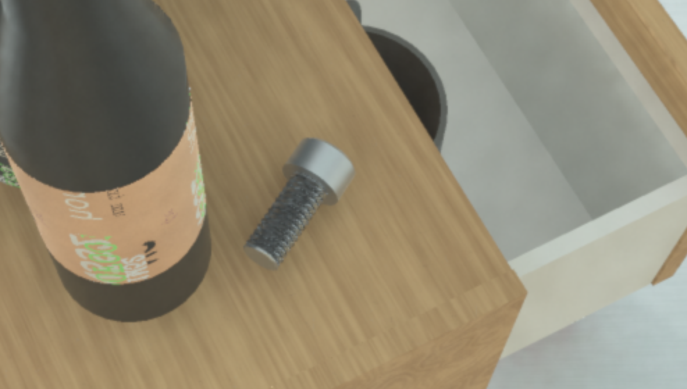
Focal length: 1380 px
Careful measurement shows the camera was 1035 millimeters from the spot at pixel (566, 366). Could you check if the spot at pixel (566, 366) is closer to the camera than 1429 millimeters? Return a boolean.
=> true
